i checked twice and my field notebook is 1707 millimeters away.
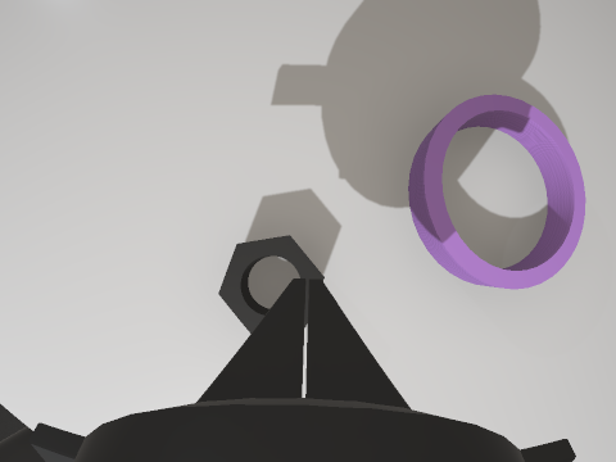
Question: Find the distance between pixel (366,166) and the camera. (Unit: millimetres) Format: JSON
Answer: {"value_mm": 172}

